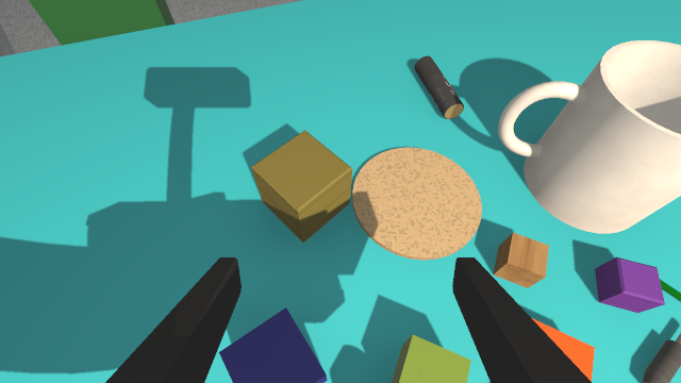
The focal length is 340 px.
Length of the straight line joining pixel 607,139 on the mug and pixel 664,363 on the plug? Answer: Straight line: 12.7 cm.
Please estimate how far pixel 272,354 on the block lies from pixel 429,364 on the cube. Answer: My estimate is 7.6 cm.
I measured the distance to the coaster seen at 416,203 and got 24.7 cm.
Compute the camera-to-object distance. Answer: 24.7 cm from the camera.
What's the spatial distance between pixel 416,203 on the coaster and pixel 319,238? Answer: Straight line: 7.4 cm.
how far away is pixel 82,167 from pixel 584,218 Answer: It comes to 36.9 cm.
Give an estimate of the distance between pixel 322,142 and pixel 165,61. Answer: 18.7 cm
